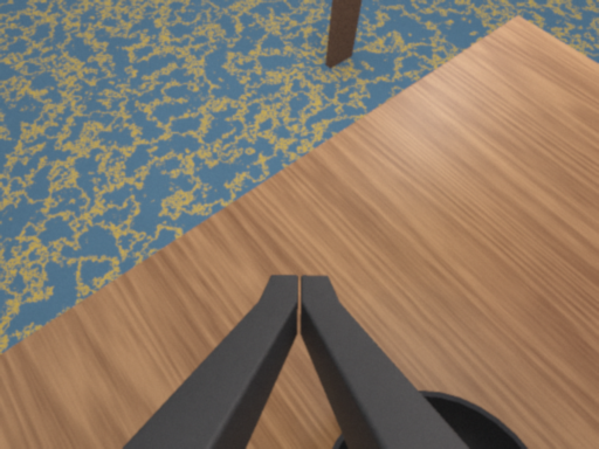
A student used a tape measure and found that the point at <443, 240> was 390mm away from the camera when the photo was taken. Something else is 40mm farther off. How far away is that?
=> 430mm
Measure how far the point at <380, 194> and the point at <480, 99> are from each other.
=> approximately 210mm
